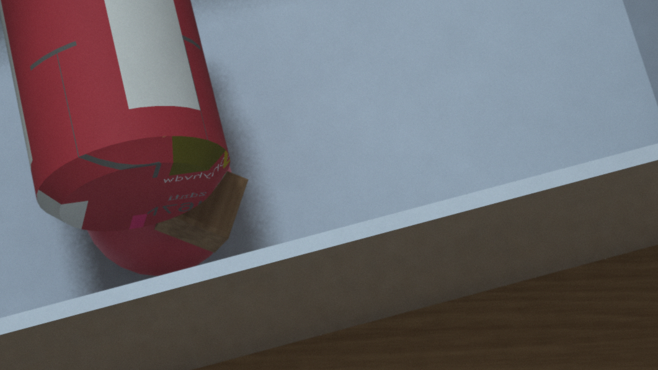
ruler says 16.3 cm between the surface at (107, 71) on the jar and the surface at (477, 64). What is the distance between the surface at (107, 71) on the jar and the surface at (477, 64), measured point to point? 16.3 cm.
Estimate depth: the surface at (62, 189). About 44.1 cm.
